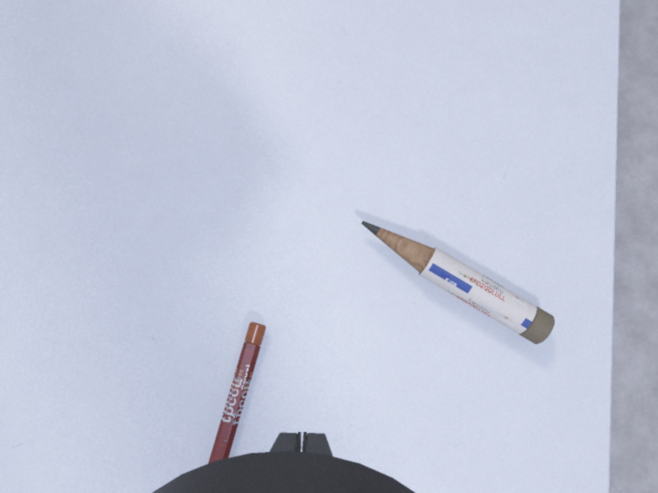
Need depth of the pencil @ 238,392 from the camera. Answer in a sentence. That's 27.1 cm.
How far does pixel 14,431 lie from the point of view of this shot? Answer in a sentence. It's 27.2 cm away.
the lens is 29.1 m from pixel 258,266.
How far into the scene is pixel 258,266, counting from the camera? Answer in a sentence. 29.1 m can't be right. It looks like about 29.1 cm.
